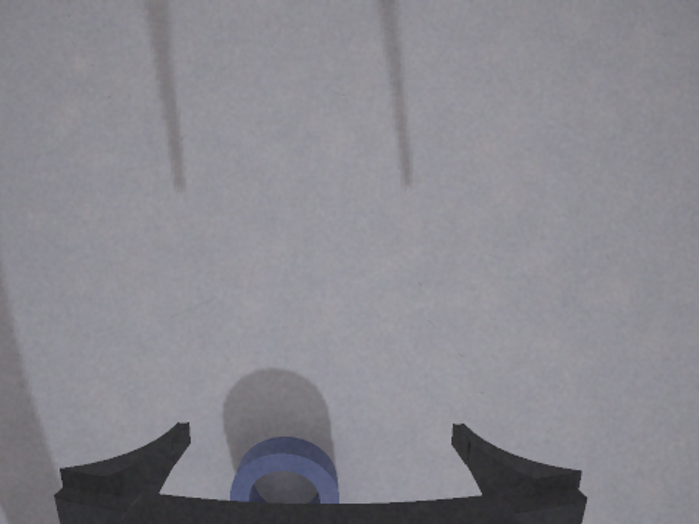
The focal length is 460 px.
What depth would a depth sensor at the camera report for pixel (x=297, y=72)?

19.9 centimeters

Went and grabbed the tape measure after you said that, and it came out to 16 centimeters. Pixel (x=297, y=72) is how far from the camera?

16 centimeters

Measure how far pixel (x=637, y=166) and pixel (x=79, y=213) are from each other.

23.1 centimeters

